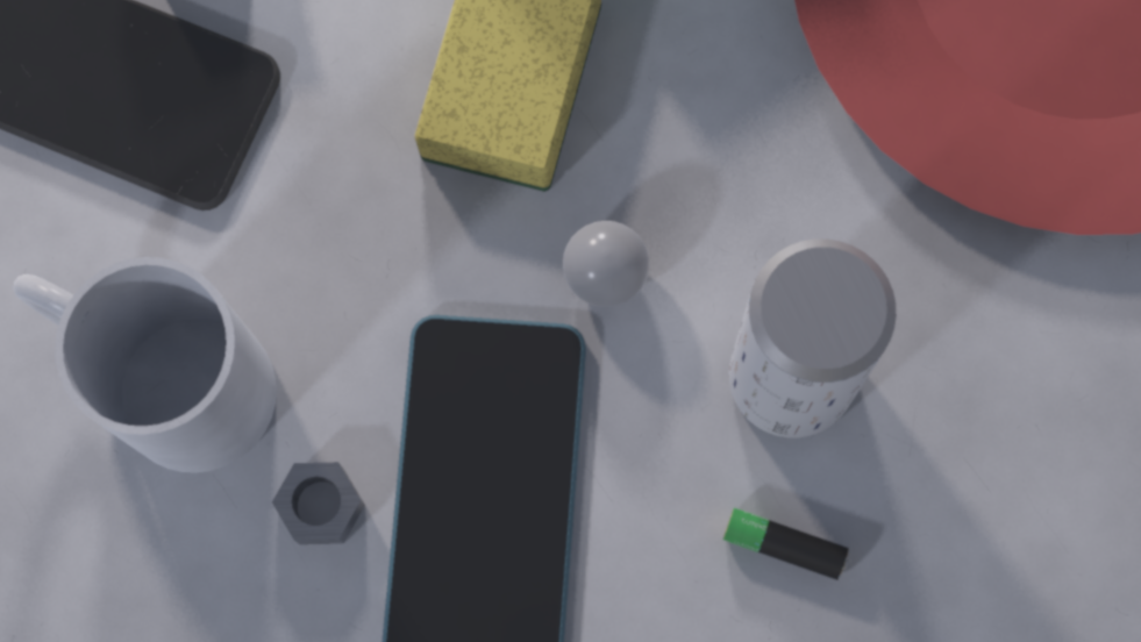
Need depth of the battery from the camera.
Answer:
845 millimetres.
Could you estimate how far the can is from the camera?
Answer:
740 millimetres.
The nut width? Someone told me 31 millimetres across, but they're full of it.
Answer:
32 millimetres.
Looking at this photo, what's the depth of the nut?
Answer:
856 millimetres.
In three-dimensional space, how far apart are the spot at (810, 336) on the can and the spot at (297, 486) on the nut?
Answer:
236 millimetres.
